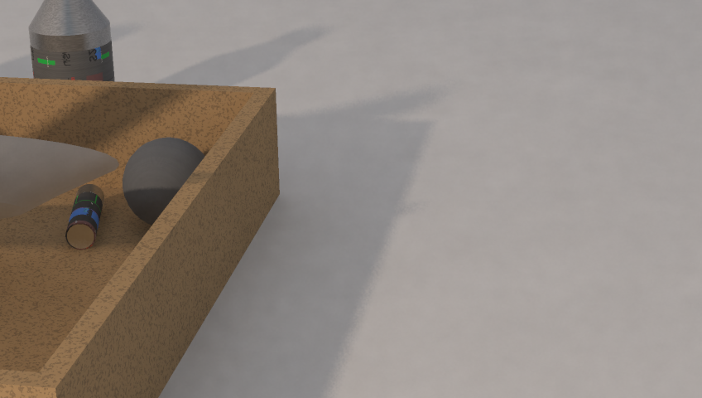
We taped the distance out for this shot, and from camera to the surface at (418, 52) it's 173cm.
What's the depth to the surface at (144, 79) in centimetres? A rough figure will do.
165
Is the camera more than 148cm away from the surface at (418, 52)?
Yes.
